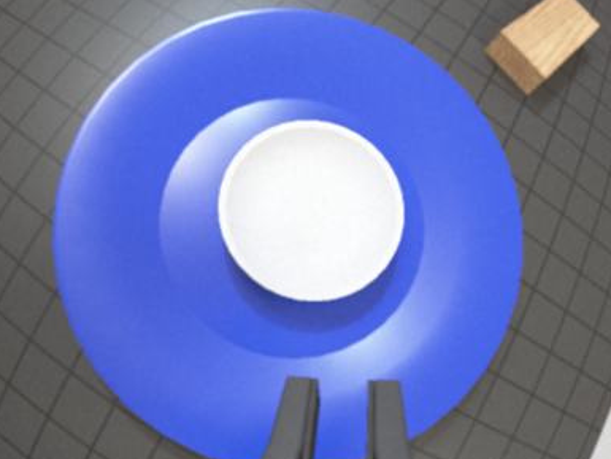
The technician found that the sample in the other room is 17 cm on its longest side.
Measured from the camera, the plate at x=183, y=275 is 21.1 cm away.
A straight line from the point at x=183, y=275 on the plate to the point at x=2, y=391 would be 12.1 cm long.
